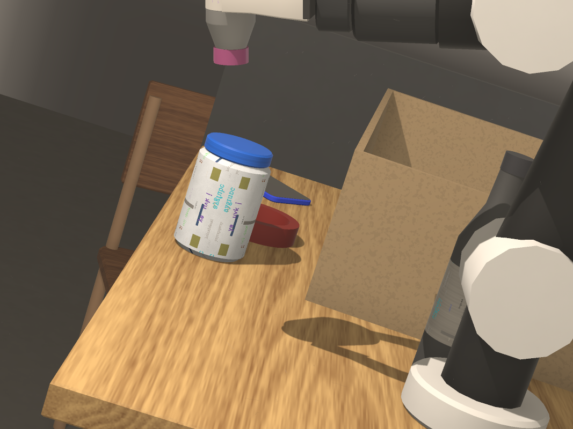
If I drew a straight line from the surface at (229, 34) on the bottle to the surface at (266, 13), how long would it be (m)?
0.047 m

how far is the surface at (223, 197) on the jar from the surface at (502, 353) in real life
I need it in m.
0.4 m

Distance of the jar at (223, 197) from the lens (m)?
1.354 m

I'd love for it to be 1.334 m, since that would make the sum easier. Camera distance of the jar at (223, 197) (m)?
1.354 m

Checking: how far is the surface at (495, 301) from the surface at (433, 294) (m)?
0.264 m

